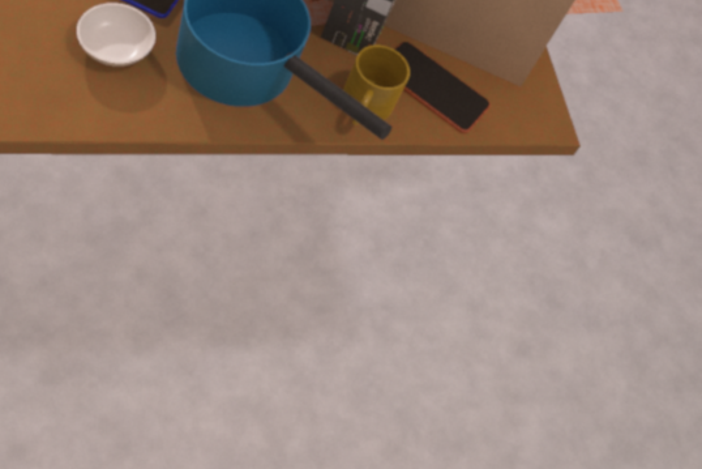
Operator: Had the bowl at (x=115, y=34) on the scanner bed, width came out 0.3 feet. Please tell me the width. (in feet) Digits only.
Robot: 0.3
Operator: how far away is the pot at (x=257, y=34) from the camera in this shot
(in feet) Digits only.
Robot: 4.6
